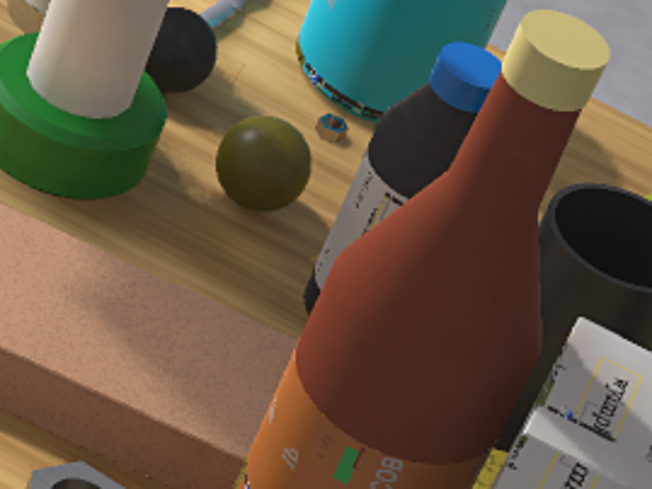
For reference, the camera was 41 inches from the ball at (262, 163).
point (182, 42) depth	42.6 inches
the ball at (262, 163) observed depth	41 inches
